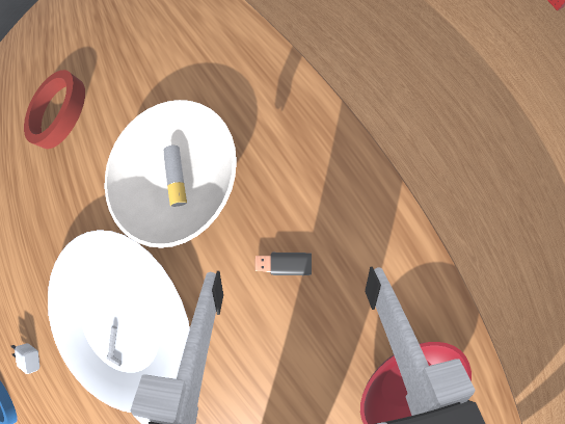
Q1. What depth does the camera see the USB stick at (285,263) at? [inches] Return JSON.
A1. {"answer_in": 8}

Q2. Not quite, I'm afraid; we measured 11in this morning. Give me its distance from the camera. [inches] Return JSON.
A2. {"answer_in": 11}

